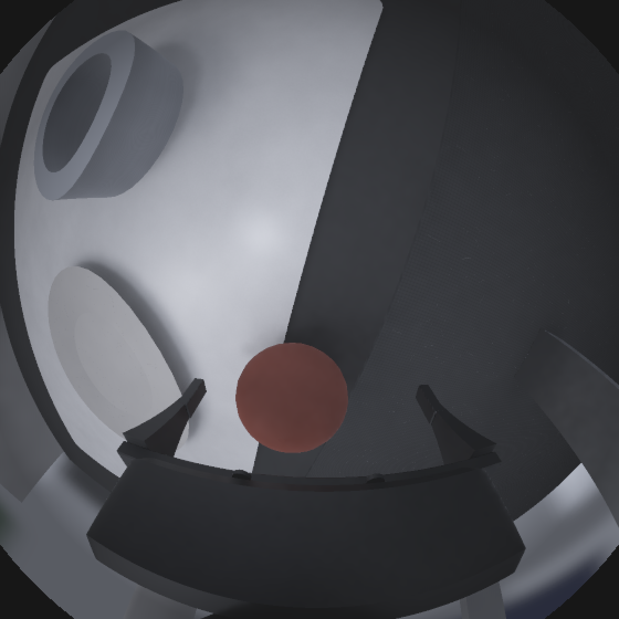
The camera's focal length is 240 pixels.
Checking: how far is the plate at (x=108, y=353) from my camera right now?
Roughly 0.158 m from the viewpoint.
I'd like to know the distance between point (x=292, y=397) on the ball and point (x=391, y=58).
My estimate is 0.183 m.
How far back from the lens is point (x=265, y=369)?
Looks like 0.099 m.
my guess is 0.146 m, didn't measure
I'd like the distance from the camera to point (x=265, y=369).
Close to 0.099 m.
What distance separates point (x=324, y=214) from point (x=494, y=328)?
1.058 m or so.
